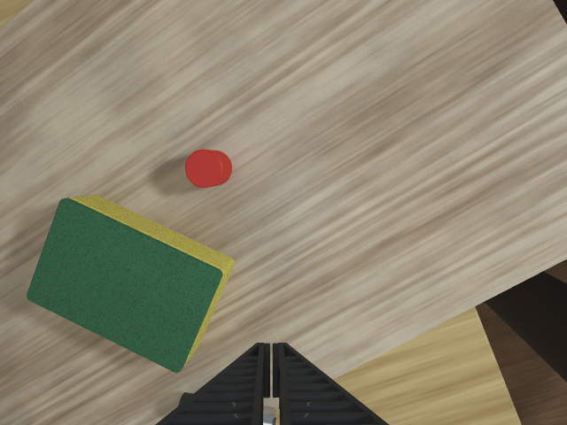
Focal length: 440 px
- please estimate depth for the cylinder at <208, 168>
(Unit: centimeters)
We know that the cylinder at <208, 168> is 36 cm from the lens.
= 36
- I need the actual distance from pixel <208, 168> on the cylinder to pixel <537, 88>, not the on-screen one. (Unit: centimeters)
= 27
